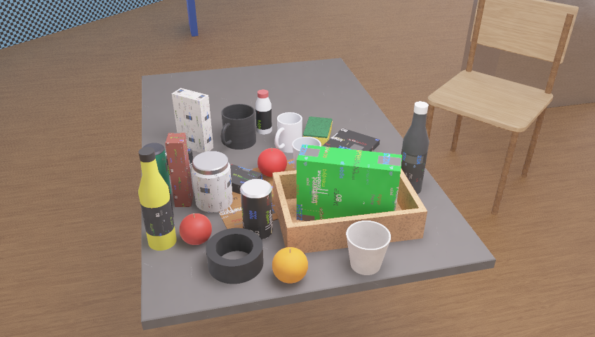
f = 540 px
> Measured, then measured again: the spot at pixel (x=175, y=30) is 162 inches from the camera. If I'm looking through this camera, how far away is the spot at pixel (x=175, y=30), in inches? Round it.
I'll go with the given 162 inches.
